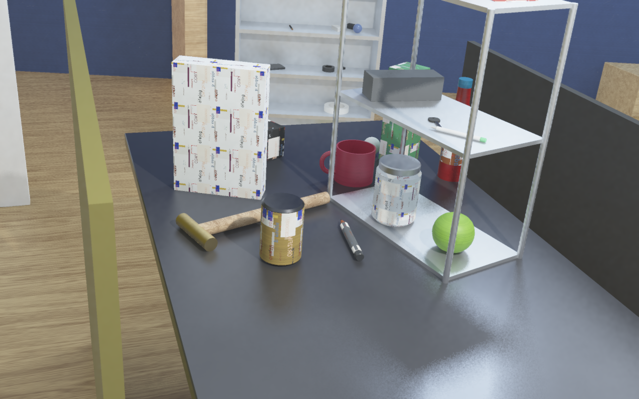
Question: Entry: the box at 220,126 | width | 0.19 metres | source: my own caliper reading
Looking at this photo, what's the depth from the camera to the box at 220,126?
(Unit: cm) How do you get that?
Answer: True size = 19.0 cm (your figure)
Edge pixels: (172, 125), (267, 129)
Size in the image = √((267 − 172)² + (129 − 125)²) = 95 px
Focal length ≈ 720 px
Depth = focal length × true size ÷ size in the image = 720 × 19.0 ÷ 95 = 144.0 cm
